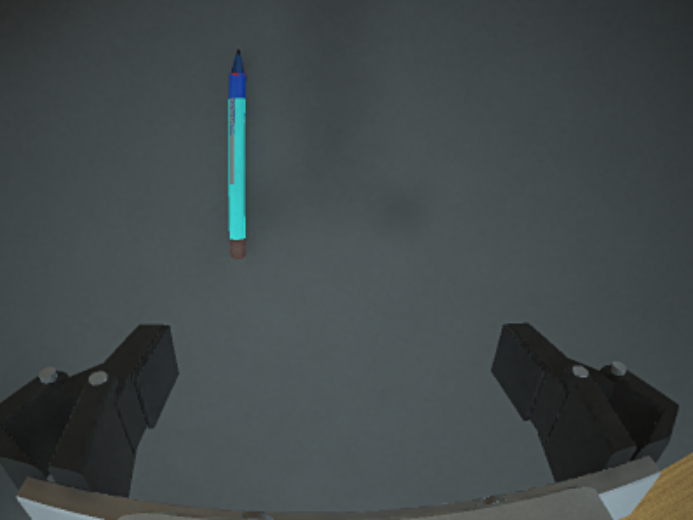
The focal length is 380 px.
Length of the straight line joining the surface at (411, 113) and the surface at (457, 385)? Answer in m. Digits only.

0.165

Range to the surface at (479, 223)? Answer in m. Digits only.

0.197

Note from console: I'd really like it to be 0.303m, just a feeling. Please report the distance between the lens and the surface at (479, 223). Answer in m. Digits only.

0.197

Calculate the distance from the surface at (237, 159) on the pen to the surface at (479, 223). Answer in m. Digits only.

0.128

